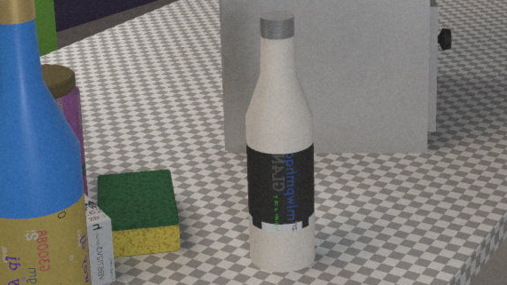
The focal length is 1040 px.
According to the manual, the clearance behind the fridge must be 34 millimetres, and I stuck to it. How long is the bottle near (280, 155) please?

236 millimetres

